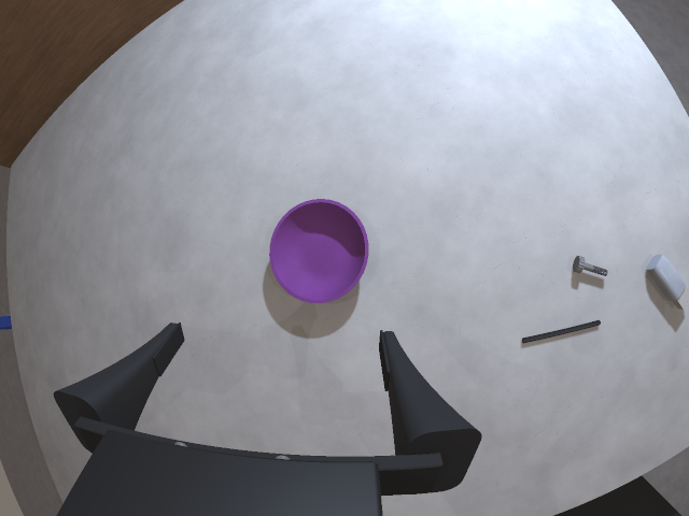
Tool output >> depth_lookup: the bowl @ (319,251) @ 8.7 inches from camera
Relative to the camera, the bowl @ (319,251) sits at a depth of 8.7 inches.
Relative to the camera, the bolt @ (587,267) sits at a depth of 6.8 inches.
